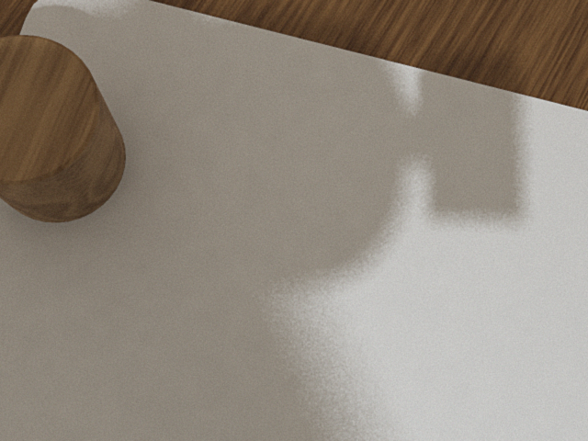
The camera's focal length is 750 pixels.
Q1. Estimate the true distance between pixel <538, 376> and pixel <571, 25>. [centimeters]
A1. ~11.7 centimetres.

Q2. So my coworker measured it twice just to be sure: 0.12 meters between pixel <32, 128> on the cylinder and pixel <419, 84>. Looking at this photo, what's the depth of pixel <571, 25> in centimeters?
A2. ~24.8 centimetres.

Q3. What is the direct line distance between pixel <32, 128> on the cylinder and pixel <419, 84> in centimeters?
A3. 12 centimetres.

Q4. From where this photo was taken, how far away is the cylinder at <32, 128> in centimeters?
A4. ~18.5 centimetres.

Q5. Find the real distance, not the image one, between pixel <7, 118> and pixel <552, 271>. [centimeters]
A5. ~16.1 centimetres.

